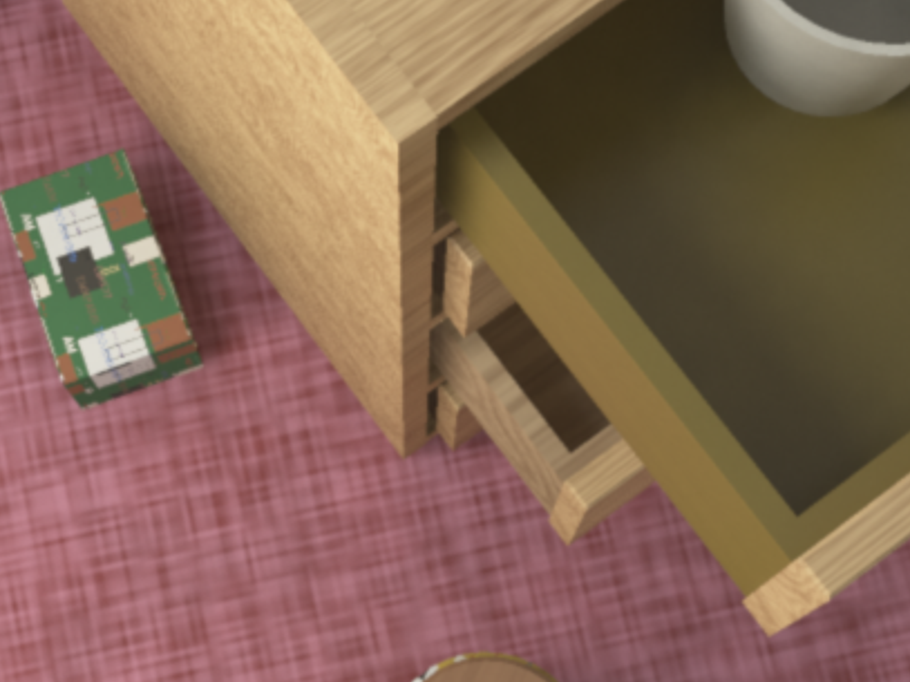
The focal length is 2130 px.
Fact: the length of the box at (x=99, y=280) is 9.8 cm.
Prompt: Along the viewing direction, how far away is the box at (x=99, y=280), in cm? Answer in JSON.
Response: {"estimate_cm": 88.3}

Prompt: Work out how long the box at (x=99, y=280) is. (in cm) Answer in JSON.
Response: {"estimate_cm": 9.8}

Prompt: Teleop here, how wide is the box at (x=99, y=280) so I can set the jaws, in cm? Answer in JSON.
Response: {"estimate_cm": 5.5}

